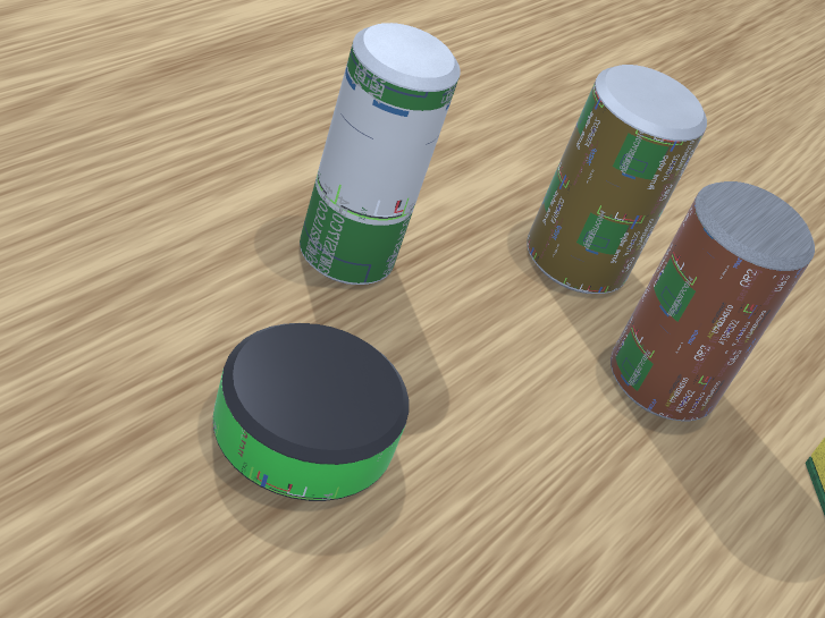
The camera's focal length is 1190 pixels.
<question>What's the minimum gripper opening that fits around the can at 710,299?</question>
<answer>2.5 inches</answer>
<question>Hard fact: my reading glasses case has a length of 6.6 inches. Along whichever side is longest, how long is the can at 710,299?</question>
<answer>5.2 inches</answer>
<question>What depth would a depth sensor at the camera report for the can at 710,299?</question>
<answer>23.3 inches</answer>
